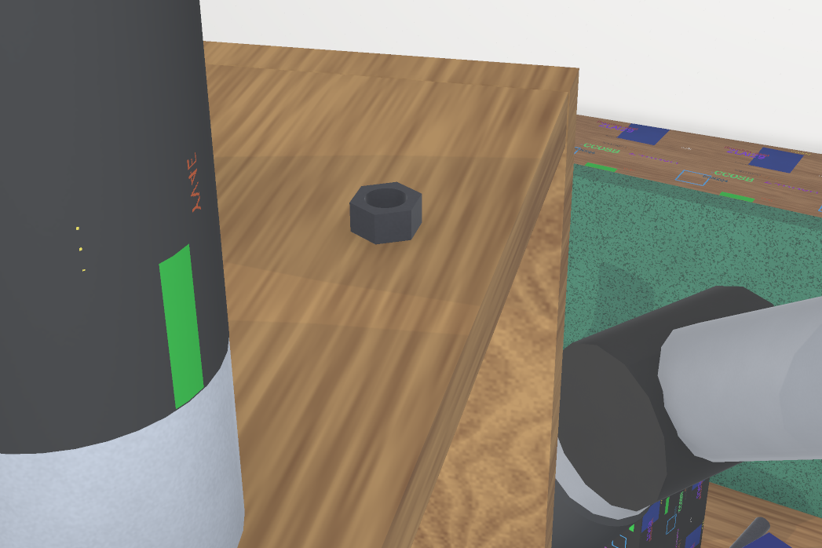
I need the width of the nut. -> I'd say 1.8 cm.
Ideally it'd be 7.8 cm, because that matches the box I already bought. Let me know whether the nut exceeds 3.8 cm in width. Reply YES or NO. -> NO.
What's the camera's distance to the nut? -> 34.9 cm, roughly.
